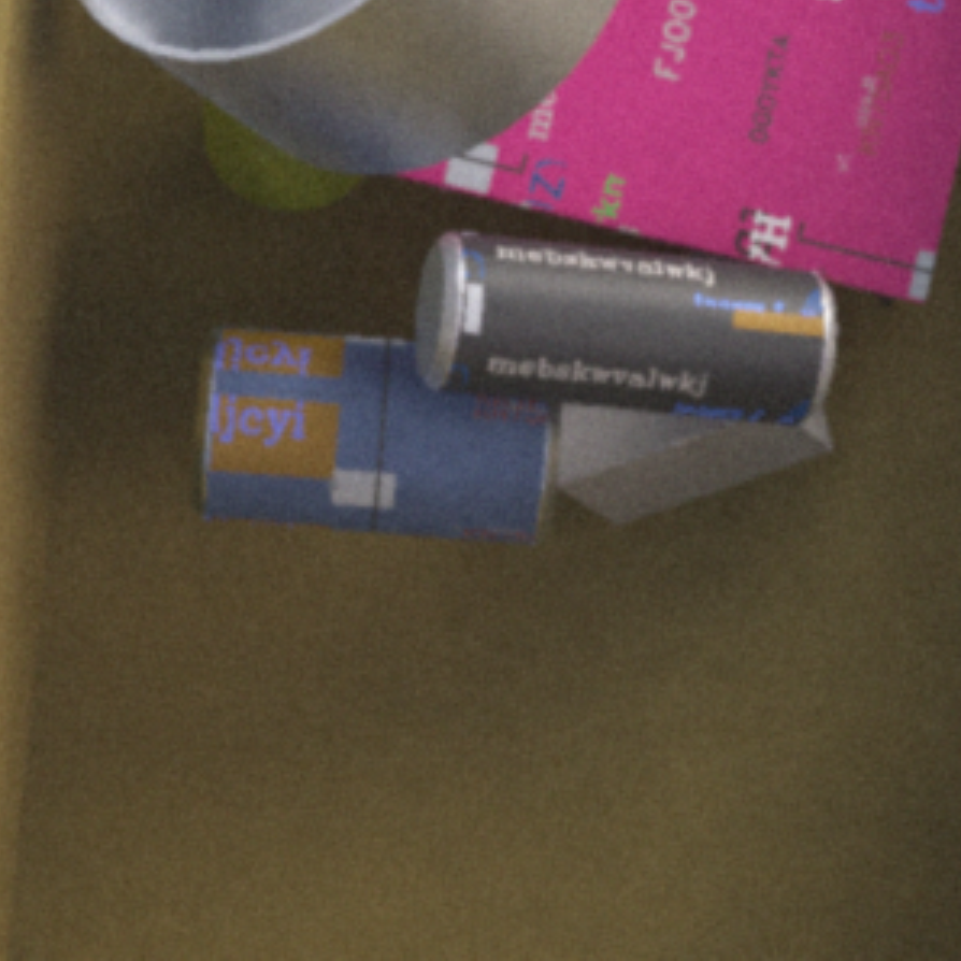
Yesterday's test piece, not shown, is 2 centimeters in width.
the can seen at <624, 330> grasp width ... 5 centimeters
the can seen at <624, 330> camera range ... 125 centimeters
